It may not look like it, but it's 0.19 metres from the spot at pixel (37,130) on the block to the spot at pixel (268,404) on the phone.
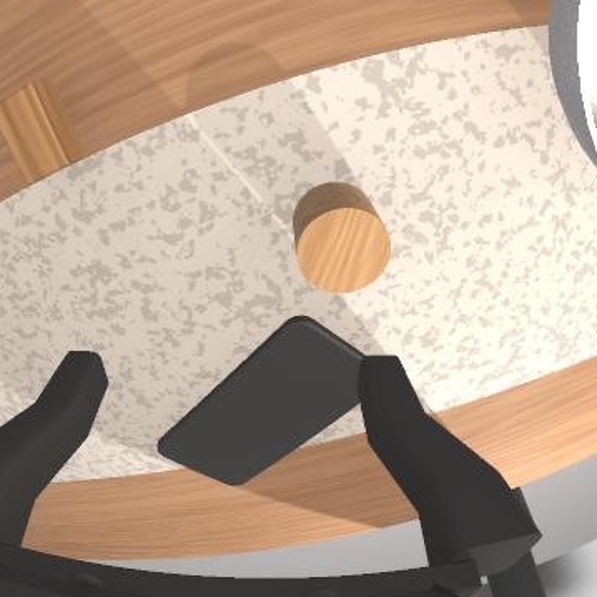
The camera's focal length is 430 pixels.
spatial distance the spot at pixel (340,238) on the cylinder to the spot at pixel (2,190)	0.165 metres
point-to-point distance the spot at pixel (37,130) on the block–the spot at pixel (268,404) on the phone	0.19 metres
